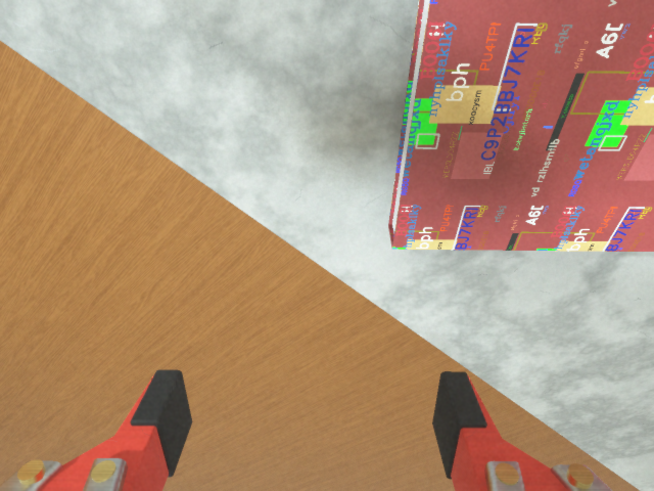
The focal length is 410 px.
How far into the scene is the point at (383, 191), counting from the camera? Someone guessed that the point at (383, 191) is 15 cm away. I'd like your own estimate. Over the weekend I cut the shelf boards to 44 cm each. 21 cm
